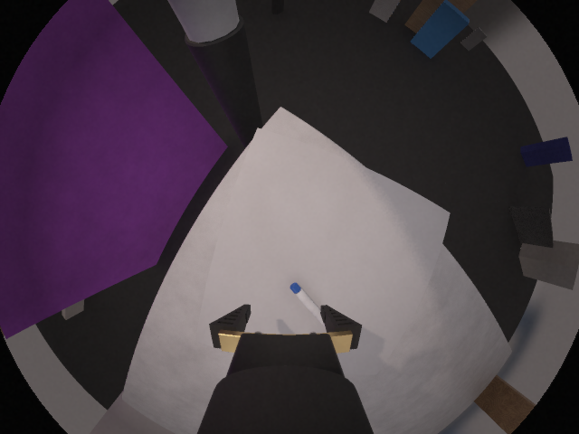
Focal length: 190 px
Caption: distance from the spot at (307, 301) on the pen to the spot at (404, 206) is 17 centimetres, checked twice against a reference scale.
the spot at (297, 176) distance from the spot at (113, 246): 73.9 centimetres
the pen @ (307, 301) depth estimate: 20.6 centimetres
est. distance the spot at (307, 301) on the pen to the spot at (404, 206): 17 centimetres
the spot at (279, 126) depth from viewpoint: 20.8 centimetres
